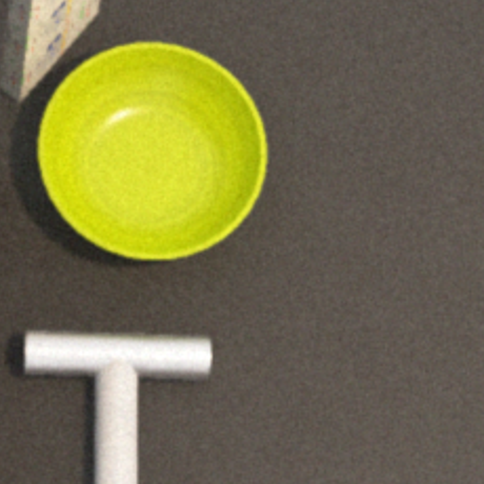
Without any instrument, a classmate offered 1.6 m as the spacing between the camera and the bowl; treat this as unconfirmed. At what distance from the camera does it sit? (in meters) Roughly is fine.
2.1 m.
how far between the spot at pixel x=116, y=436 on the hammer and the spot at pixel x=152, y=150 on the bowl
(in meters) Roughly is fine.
0.2 m.
